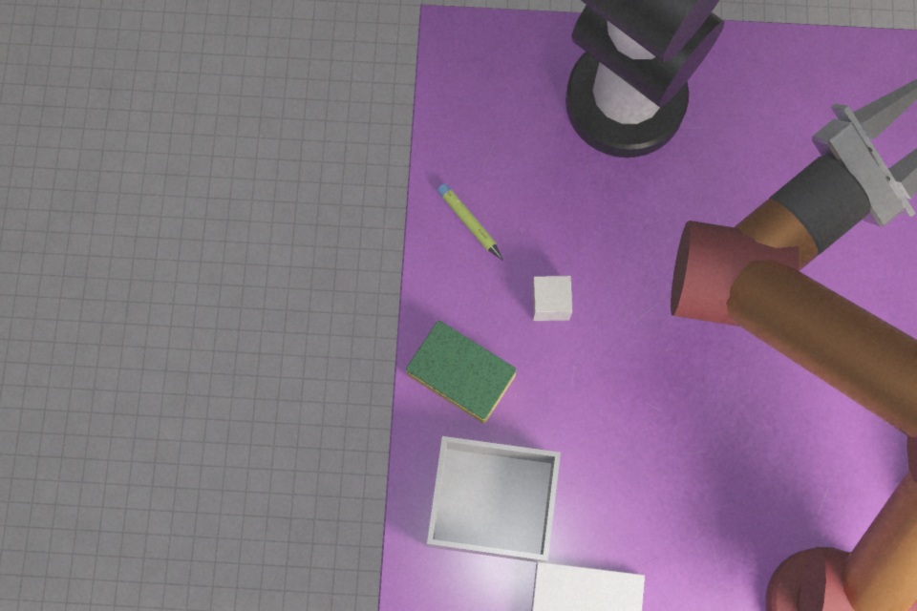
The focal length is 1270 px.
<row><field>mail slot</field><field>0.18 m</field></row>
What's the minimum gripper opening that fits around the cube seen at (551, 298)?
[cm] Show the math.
Distance from the camera ≈ 137.9 cm
Edge pixels: (532, 298), (571, 298)
Size in pixels = 571 - 532 = 39 px
Actual size = distance from the camera · size in pixels / focal length = 137.9 · 39 / 1270 = 4.2 cm
